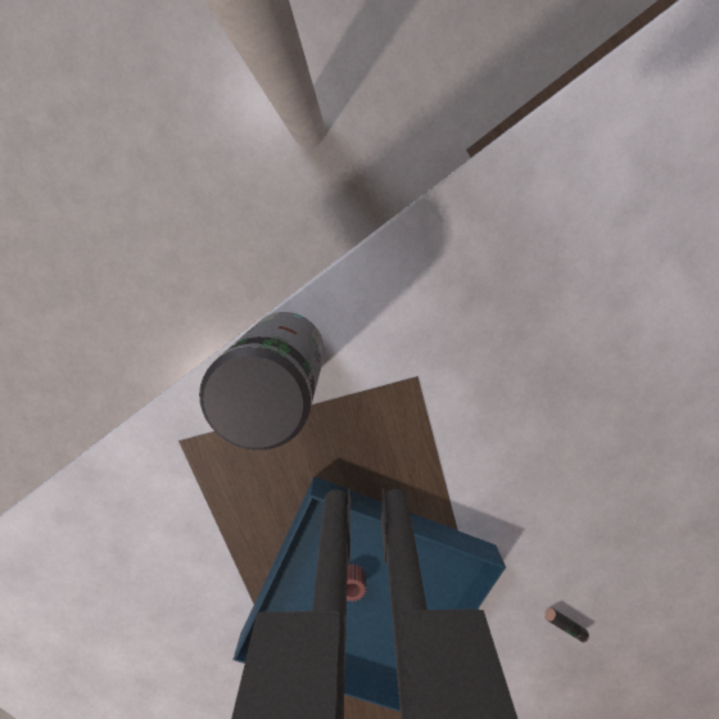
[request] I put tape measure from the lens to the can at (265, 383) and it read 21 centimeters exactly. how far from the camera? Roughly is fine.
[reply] 21 centimeters
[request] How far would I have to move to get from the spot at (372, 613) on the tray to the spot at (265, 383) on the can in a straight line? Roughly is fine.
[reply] 30 centimeters
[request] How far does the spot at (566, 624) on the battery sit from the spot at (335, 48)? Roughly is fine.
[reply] 111 centimeters
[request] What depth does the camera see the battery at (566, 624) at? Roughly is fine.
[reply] 38 centimeters
